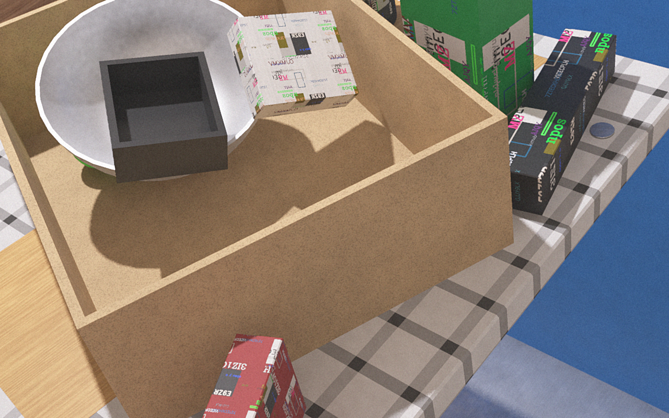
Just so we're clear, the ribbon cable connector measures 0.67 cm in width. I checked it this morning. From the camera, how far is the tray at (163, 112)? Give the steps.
Physical size ~ 8.3 cm
Opposite edges: (107, 122), (219, 108)
Size in the image = sqrt((219 - 107)**2 + (122 - 108)**2) = 113 px
Focal length ~ 890 px
Distance = focal length * physical size / size in the image = 890 * 8.3 / 113 = 65.4 cm
